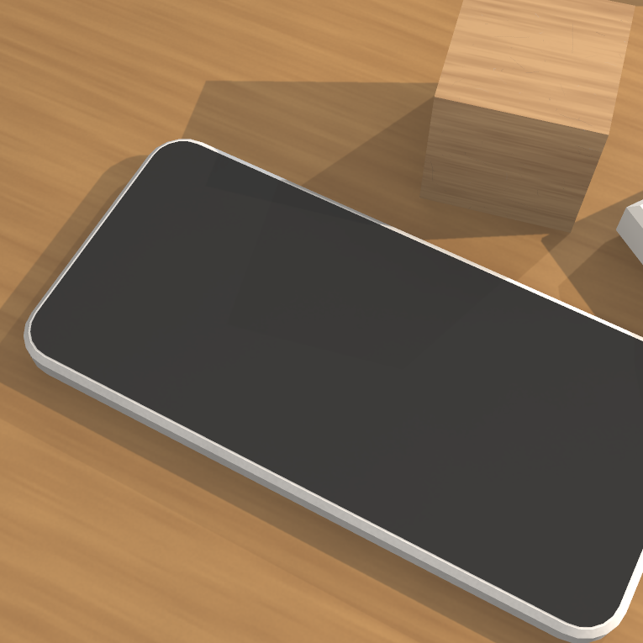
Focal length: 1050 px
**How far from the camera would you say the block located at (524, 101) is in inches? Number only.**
9.4

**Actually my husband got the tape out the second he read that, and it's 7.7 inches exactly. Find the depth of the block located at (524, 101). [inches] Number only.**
7.7

